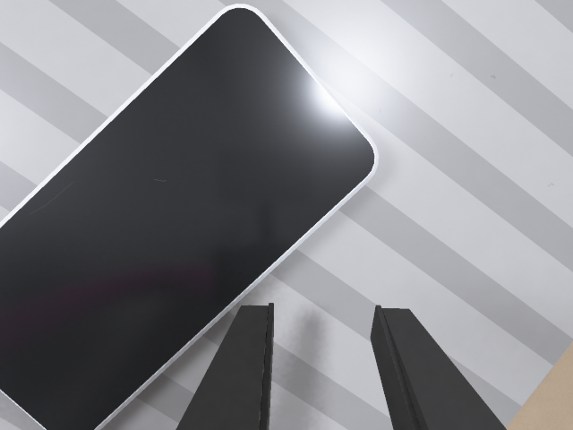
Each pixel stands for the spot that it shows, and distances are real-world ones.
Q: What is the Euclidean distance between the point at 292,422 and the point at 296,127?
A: 0.115 m
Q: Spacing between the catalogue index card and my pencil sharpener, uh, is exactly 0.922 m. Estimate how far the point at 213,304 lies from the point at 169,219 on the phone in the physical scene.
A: 0.034 m
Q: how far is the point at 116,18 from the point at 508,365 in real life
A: 0.2 m
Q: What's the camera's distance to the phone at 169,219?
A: 0.126 m
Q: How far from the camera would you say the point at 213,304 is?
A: 0.131 m
